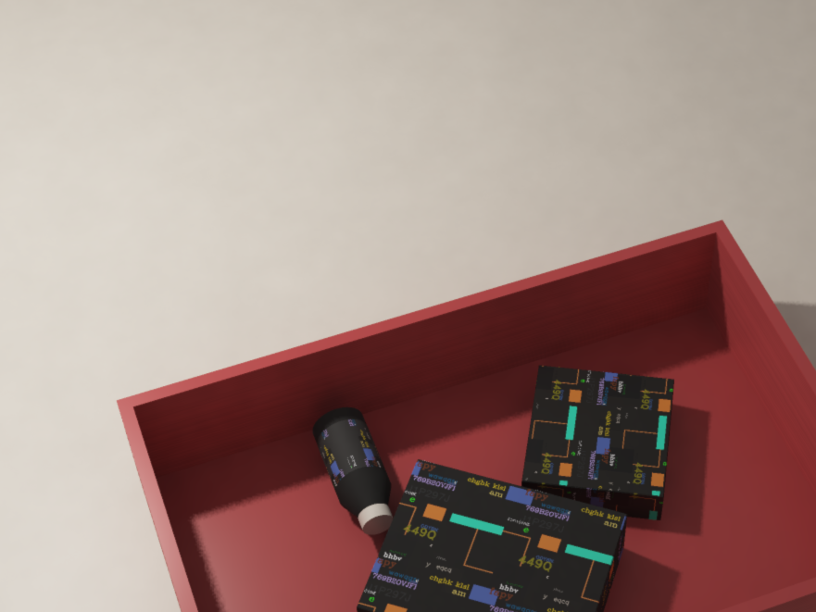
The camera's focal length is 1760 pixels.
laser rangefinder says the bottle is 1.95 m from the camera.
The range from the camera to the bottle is 1.95 m.
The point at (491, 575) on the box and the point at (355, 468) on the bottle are 0.21 m apart.
